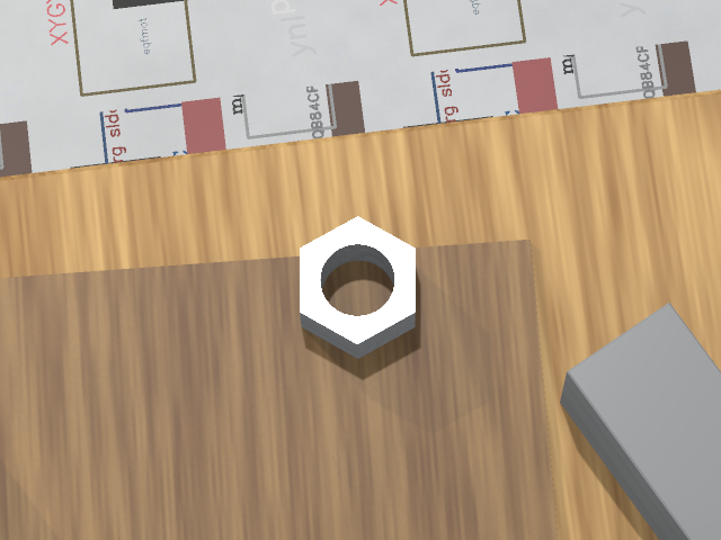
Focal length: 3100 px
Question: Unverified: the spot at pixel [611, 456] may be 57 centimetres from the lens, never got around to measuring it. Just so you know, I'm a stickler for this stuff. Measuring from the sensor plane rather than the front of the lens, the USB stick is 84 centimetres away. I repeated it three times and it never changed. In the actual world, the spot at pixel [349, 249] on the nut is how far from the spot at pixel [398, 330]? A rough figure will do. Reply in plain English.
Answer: I'd say 3 centimetres.

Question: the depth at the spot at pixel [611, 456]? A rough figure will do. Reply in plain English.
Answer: 85 centimetres.

